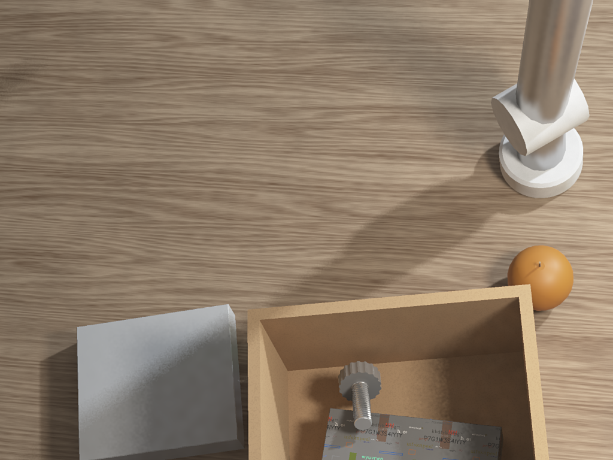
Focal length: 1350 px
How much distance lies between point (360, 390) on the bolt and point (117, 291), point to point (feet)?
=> approximately 1 foot
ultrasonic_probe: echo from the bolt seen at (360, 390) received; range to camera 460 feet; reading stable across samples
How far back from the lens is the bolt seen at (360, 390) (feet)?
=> That 460 feet doesn't fit this picture. I'd estimate 5 feet.
